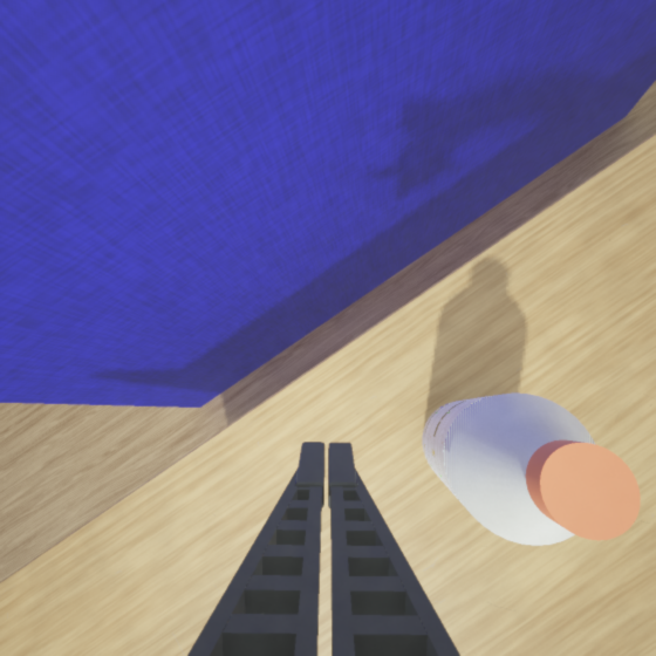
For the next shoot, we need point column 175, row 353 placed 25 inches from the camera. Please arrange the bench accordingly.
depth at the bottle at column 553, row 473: 4.8 inches
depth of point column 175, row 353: 32.2 inches
